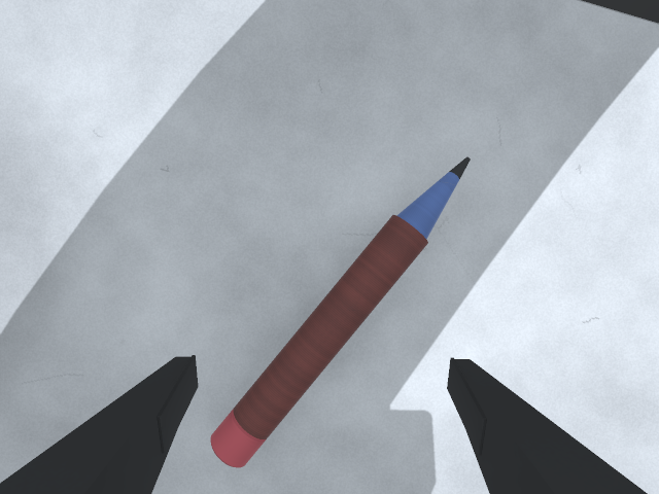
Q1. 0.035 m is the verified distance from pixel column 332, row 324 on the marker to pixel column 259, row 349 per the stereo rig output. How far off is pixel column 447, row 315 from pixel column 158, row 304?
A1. 0.113 m

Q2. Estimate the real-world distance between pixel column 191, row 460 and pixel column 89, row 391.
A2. 0.048 m

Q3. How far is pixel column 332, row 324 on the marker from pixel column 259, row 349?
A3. 0.035 m

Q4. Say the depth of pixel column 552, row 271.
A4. 0.157 m

